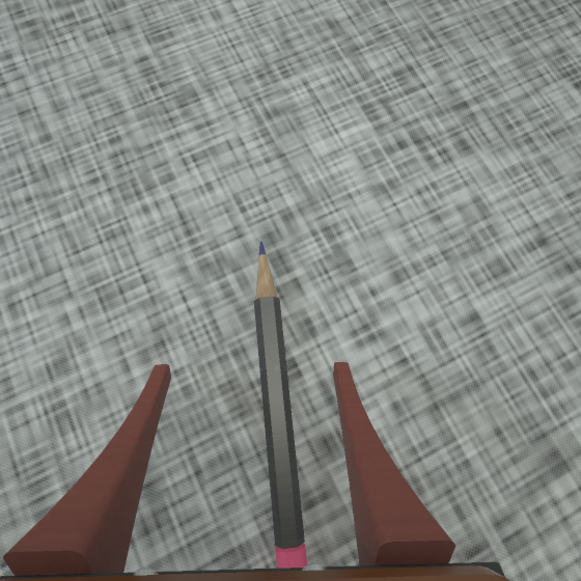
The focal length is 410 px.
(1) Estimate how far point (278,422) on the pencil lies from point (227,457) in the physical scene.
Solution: 2.6 centimeters.
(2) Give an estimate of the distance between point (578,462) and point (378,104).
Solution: 18.2 centimeters.
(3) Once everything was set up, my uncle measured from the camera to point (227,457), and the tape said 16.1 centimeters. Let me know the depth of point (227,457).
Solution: 16.1 centimeters.
